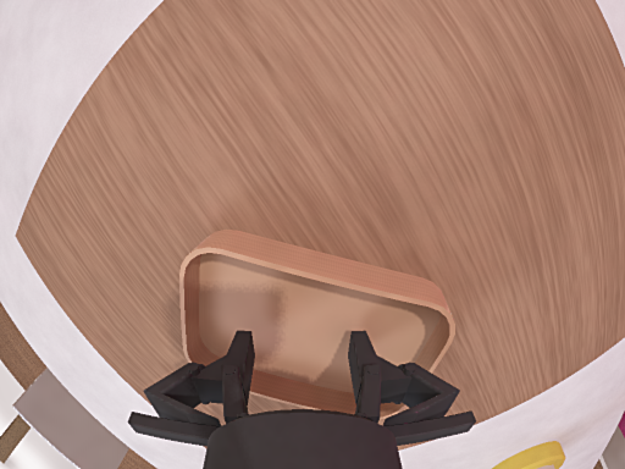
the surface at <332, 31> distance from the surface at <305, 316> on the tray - 12.2 cm
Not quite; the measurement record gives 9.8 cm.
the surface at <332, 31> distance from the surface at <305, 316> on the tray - 9.8 cm
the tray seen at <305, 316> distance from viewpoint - 11 cm
